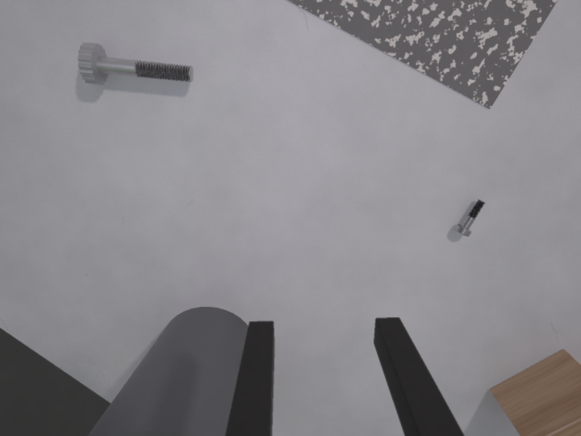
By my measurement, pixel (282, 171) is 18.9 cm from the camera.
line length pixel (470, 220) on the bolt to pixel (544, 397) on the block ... 11.9 cm.
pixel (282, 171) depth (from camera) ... 18.9 cm.
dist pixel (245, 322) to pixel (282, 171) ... 9.3 cm.
